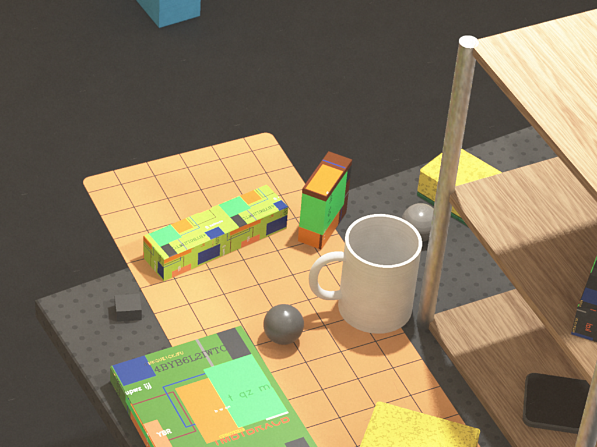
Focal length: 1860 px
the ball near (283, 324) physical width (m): 0.04
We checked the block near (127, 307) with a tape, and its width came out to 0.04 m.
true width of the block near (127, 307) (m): 0.04
